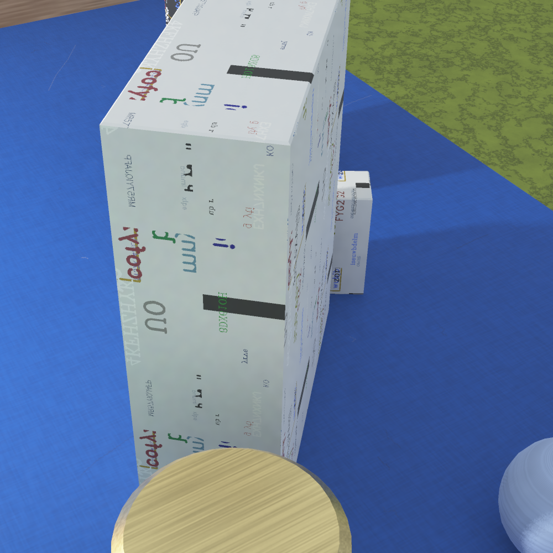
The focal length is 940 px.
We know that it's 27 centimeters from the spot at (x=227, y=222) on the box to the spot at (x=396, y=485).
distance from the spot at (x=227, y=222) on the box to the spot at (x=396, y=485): 27 centimeters.
